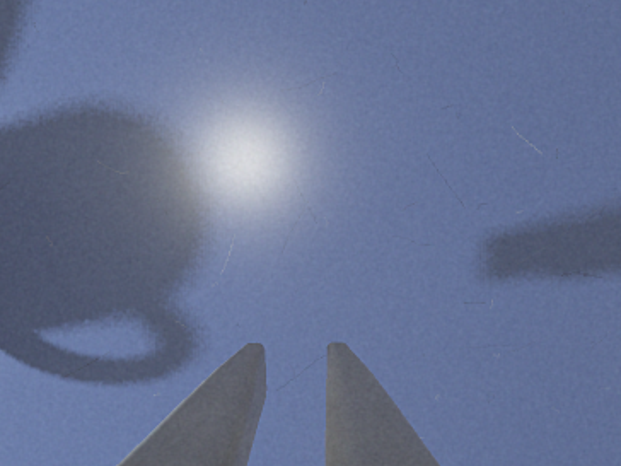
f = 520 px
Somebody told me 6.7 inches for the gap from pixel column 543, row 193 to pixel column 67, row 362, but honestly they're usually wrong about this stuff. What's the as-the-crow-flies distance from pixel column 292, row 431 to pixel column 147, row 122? Close to 5 inches.
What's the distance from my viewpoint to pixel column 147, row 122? Maybe 7.1 inches.
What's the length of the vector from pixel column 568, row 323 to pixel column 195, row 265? Around 5.6 inches.
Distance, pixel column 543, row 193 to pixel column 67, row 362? Roughly 7.4 inches.
